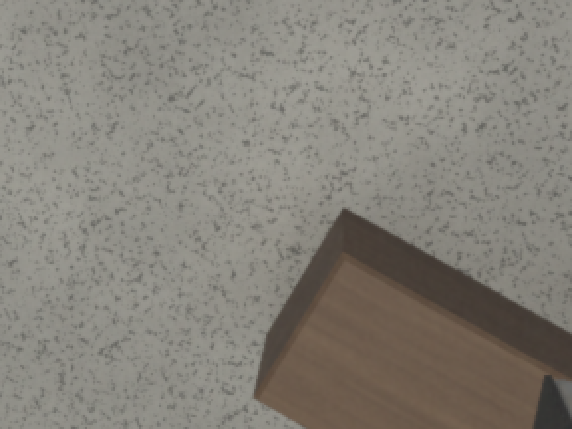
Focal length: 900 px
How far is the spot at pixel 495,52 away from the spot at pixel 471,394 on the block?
Roughly 0.08 m.
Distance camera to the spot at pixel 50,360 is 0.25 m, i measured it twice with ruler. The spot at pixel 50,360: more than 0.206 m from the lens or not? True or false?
true
